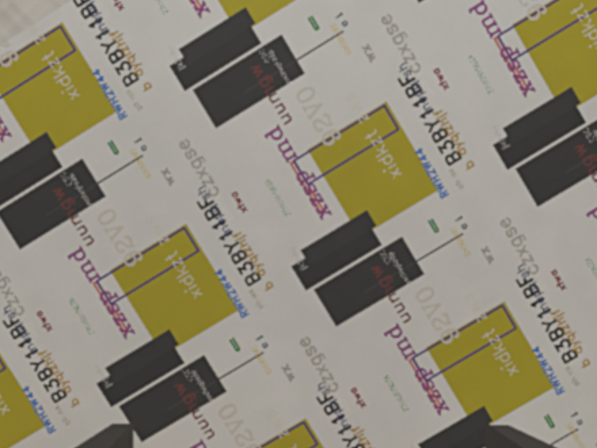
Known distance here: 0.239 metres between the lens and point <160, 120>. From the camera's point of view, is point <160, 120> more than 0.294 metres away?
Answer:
No.
